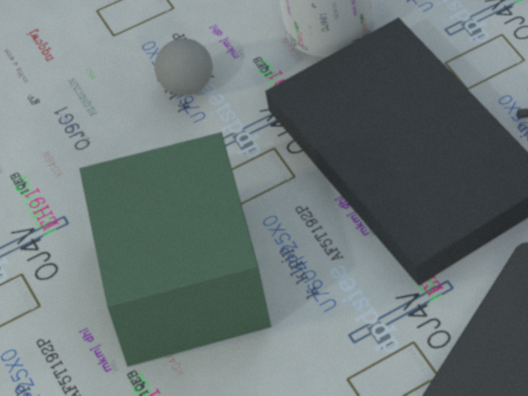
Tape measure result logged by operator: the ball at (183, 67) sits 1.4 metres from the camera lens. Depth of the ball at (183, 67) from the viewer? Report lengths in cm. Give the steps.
Depth ≈ 140.0 cm (as stated)
So the depth is 140.0 cm.
